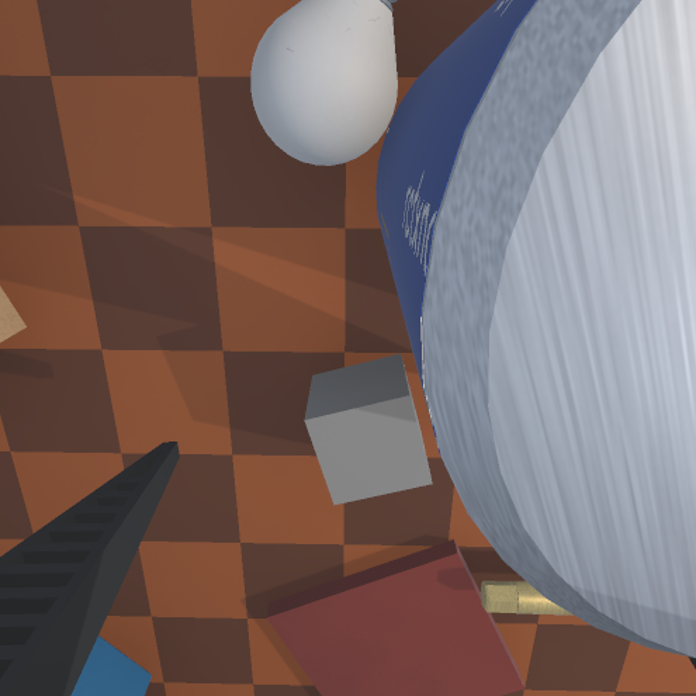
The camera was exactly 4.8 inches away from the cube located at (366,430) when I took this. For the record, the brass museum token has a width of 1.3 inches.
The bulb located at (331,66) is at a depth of 3.6 inches.
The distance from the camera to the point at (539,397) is 1.4 inches.
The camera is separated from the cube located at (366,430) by 4.8 inches.
